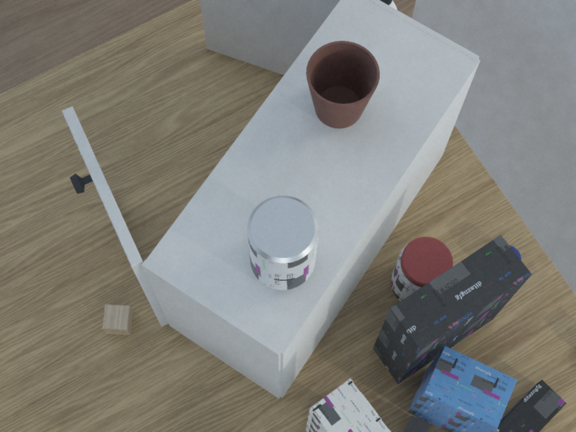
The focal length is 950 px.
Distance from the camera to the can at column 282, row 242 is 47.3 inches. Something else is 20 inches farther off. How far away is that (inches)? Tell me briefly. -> That would be 67.3 inches.
